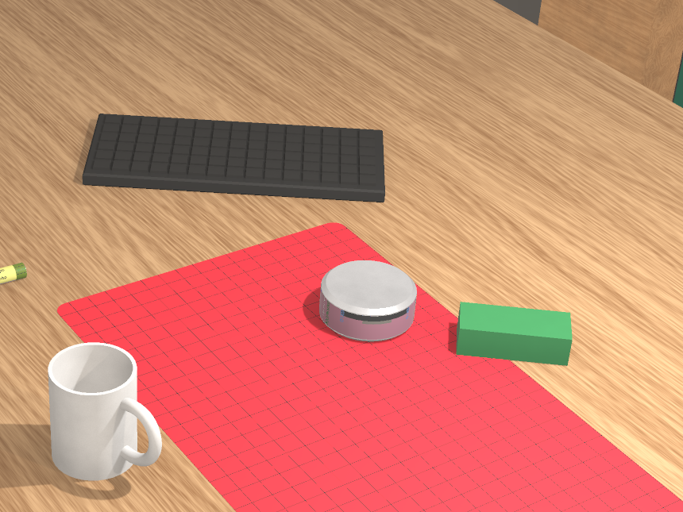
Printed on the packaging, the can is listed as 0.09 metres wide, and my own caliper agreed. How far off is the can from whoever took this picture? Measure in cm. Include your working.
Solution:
Real size ≈ 9.0 cm, as given
Opposite edges: (320, 300), (415, 300)
Size in the image = 415 − 320 = 95 px
Focal length ≈ 1610 px
Depth = focal length × real size / size in the image = 1610 × 9.0 / 95 = 152.5 cm
